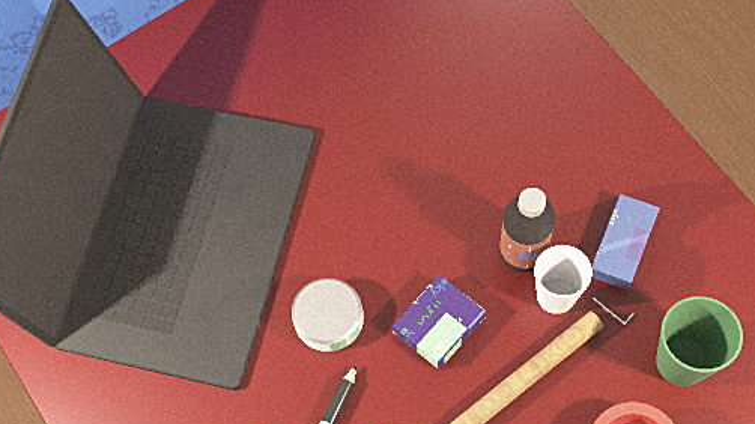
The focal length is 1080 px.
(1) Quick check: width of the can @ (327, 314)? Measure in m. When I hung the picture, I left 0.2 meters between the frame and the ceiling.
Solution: About 0.08 meters across.
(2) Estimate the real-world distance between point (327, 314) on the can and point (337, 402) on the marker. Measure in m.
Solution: Close to 0.11 meters.
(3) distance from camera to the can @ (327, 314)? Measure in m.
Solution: Its depth is about 1.28 meters.
